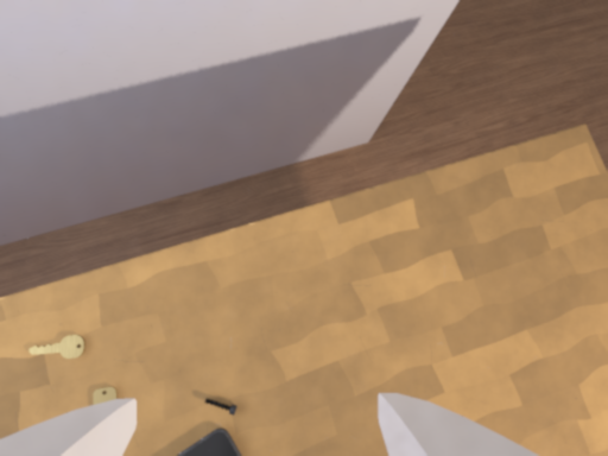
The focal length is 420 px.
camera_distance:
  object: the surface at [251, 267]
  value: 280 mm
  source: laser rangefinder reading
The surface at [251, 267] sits 280 mm from the camera.
